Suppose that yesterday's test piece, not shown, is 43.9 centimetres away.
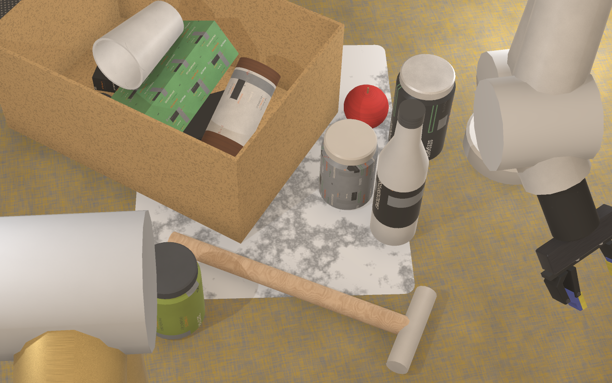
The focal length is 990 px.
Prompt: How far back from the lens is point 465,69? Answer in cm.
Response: 146.5 centimetres

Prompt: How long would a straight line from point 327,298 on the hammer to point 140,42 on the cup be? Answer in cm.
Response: 39.3 centimetres

